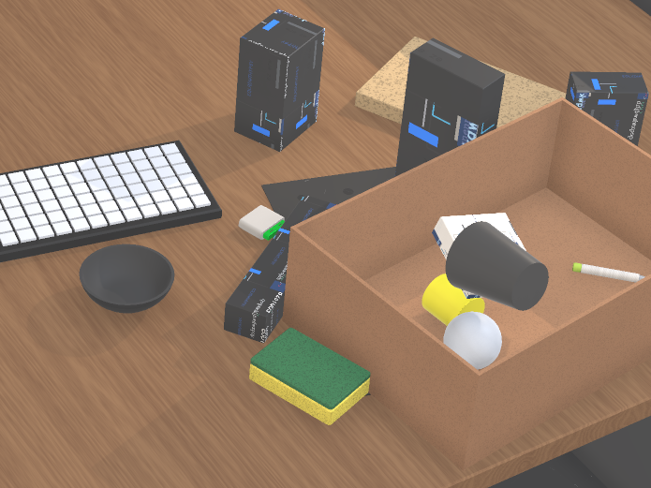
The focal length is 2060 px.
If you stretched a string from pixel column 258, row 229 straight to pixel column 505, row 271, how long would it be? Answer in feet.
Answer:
Approximately 1.1 ft
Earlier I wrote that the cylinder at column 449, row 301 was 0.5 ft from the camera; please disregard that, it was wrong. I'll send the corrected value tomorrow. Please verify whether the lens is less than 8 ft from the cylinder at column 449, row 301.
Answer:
Yes
